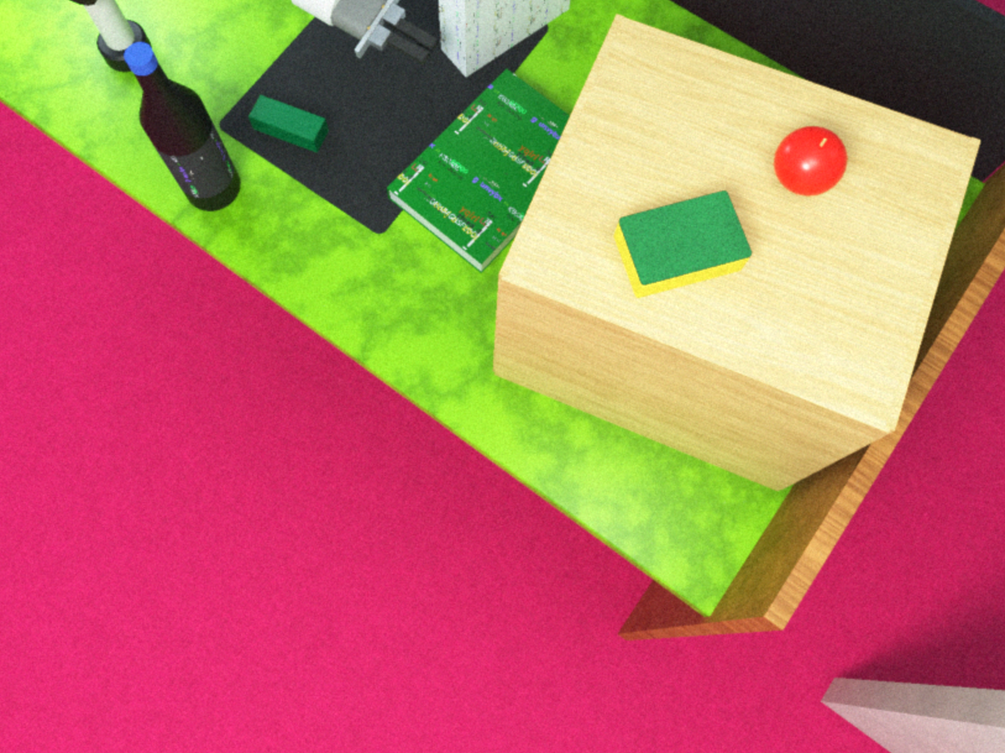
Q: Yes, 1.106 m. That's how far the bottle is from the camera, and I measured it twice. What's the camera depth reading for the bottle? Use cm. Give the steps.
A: Distance from the camera = 110.6 cm, as given
So the depth is 110.6 cm.
